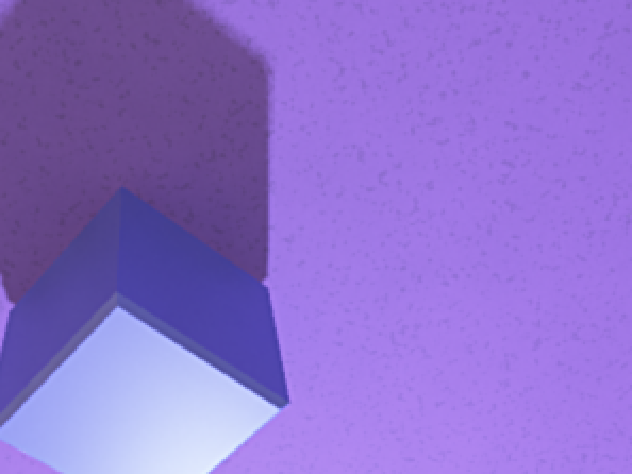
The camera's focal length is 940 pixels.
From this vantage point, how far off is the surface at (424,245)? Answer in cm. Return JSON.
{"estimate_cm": 20.7}
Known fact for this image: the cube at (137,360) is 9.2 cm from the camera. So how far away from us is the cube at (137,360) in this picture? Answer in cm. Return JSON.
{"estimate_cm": 9.2}
